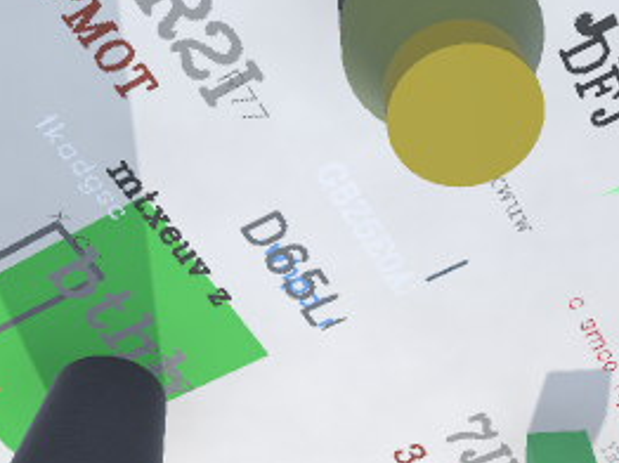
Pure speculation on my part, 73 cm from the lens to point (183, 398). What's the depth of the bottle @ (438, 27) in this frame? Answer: About 17.5 cm.
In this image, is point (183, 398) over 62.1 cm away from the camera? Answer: No
